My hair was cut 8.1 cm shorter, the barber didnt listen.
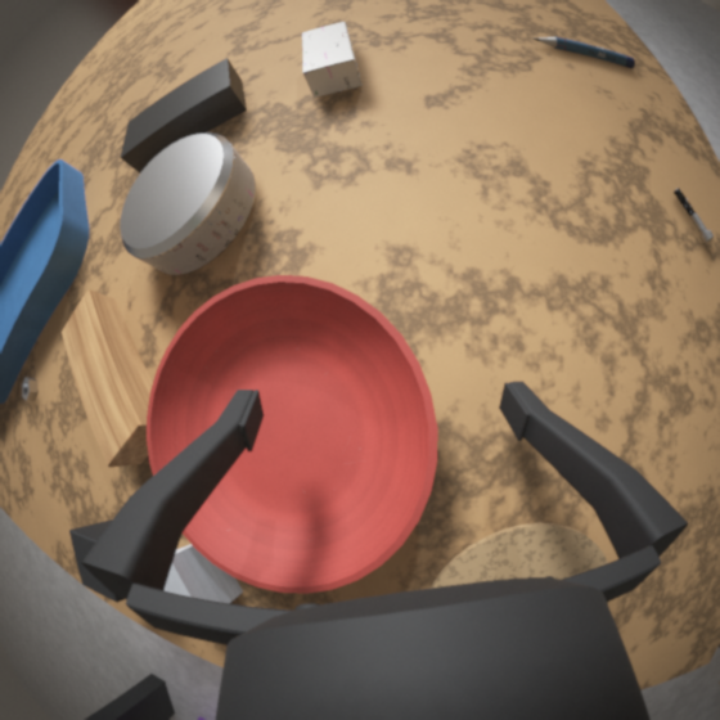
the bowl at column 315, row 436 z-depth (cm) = 14.4
